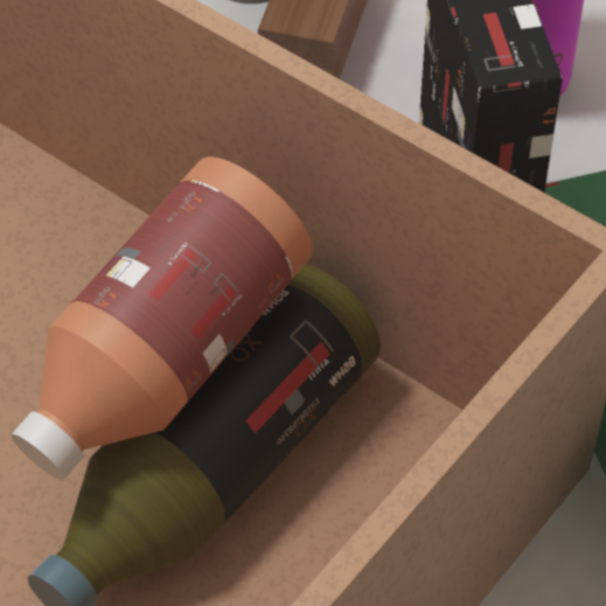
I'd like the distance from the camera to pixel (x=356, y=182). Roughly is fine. 0.84 m
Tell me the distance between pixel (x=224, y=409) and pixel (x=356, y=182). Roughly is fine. 0.12 m
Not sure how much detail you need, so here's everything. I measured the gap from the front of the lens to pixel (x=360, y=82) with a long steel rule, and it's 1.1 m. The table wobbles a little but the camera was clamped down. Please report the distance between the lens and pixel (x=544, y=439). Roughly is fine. 0.83 m
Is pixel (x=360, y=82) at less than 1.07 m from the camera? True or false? false
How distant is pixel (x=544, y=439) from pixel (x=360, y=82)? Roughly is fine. 0.34 m
